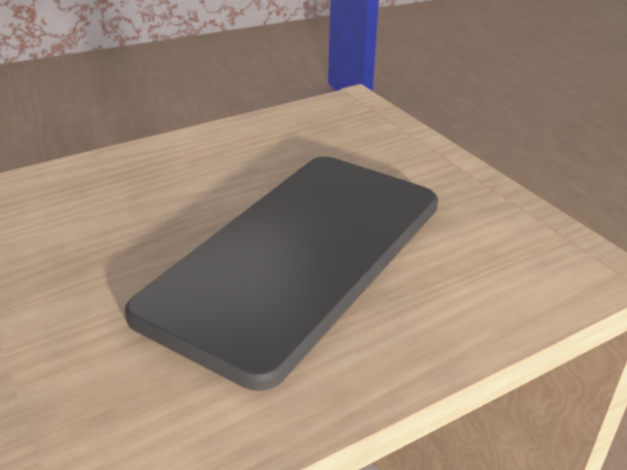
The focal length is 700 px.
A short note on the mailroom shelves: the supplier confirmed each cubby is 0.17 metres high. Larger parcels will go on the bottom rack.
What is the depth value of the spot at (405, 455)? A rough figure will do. 0.53 metres
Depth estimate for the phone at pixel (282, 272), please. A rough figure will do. 0.29 metres
